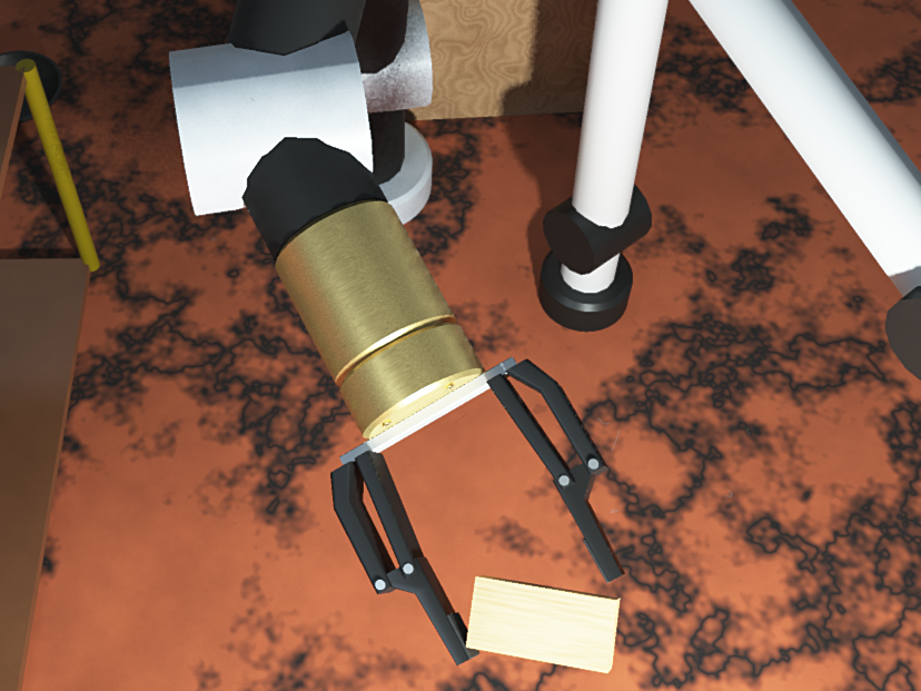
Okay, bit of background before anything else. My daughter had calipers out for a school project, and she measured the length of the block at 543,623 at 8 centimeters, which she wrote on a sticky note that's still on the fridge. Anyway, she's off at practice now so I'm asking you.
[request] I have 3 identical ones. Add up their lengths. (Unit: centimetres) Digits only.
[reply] 24
